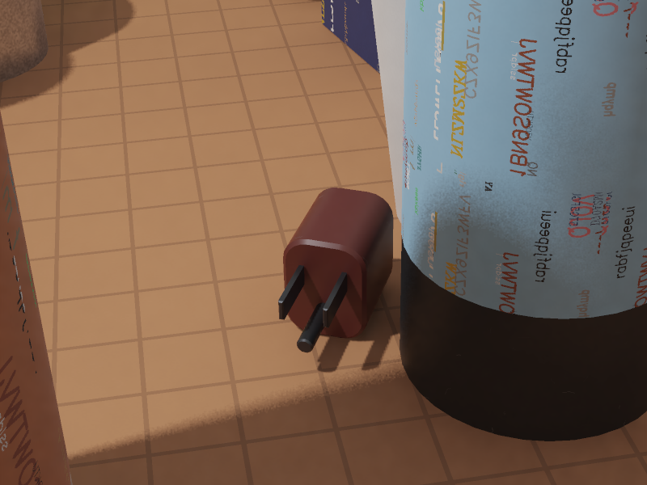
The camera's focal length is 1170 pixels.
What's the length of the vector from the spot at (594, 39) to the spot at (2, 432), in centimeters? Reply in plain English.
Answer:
Just about 14 cm.
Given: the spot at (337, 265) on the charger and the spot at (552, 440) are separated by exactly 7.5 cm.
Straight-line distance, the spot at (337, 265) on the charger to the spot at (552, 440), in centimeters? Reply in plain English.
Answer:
Straight line: 7.5 cm.
